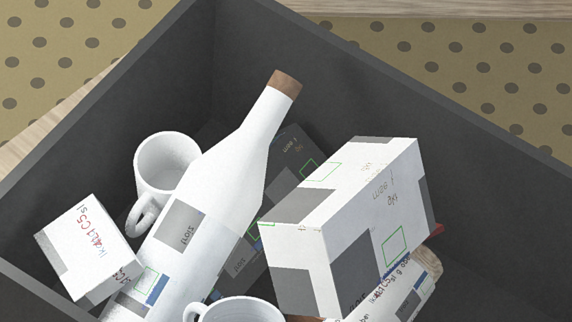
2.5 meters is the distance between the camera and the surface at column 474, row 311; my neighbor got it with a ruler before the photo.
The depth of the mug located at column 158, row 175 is 2.49 meters.
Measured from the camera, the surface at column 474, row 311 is 2.5 meters away.
